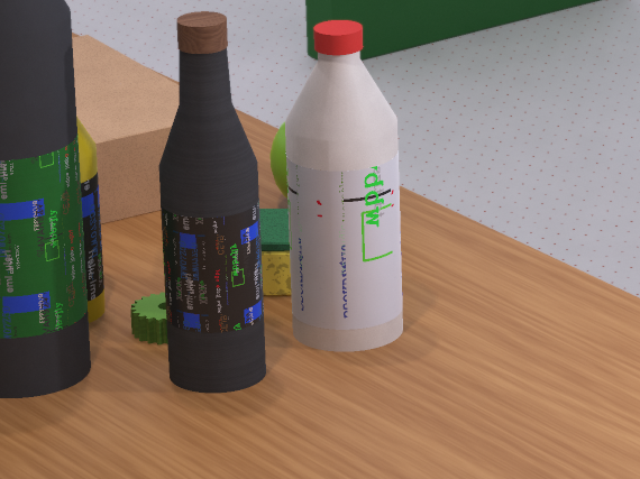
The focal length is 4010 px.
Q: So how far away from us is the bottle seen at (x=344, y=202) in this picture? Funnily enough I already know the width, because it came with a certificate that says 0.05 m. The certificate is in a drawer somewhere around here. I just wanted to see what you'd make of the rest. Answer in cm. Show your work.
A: Actual size = 5.0 cm (from the question)
Edges: (288, 187), (399, 184)
Size in the image = sqrt((399 - 288)^2 + (187 - 184)^2) = 111 px
Distance = focal length * actual size / size in the image = 4010 * 5.0 / 111 = 180.6 cm
